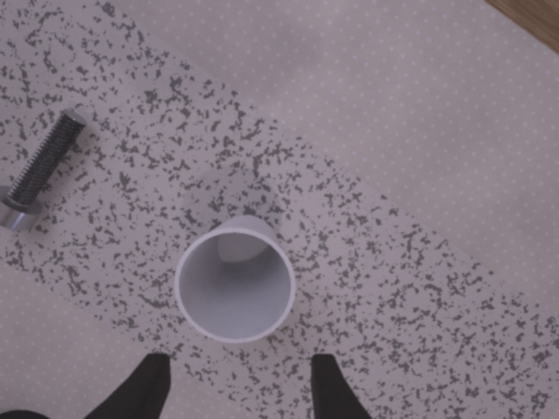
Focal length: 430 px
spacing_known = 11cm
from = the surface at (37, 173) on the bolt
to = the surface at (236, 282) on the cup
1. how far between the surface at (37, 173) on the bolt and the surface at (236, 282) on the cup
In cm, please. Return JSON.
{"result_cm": 11}
